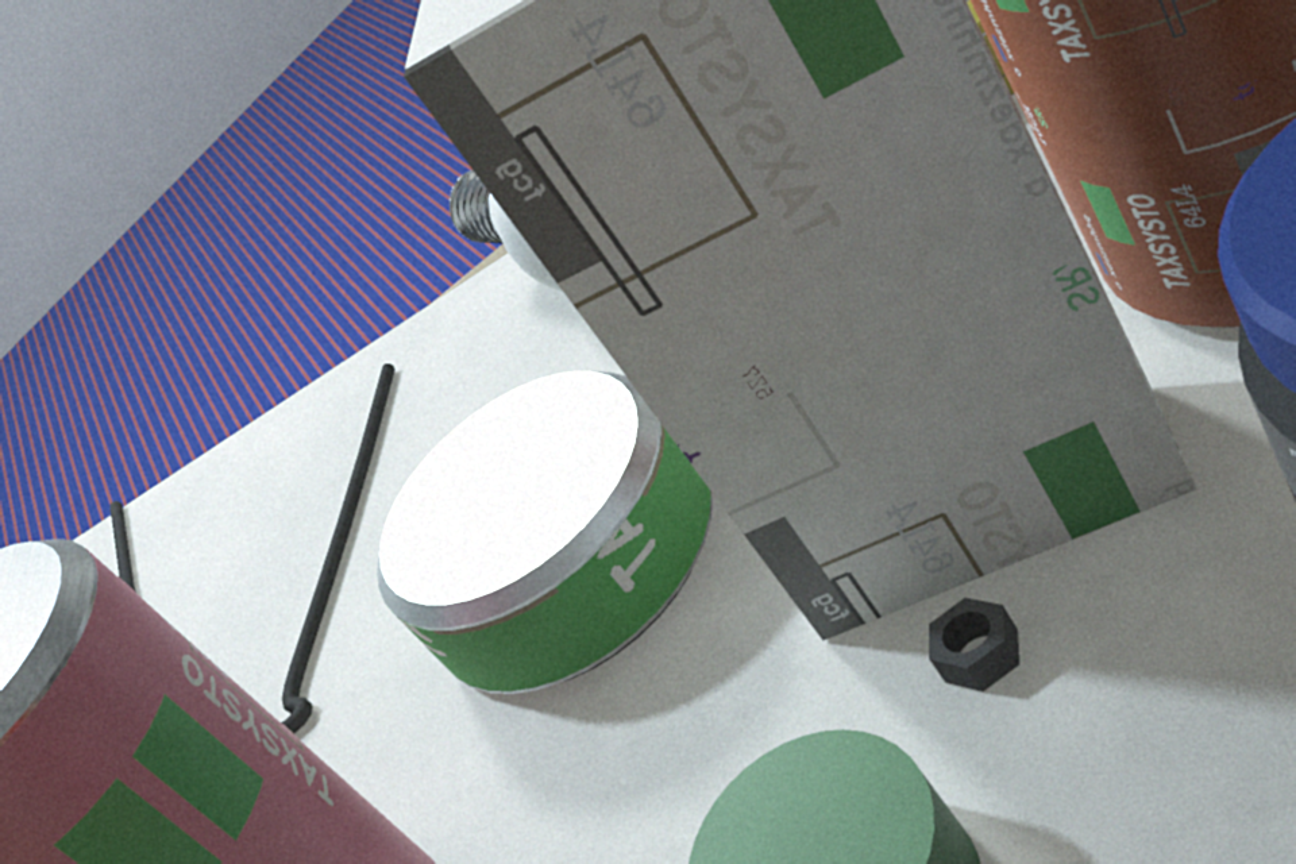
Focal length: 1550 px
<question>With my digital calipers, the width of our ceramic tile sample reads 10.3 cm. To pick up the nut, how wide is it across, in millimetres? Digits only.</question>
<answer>18</answer>
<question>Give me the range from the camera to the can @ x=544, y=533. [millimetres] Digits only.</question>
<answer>366</answer>
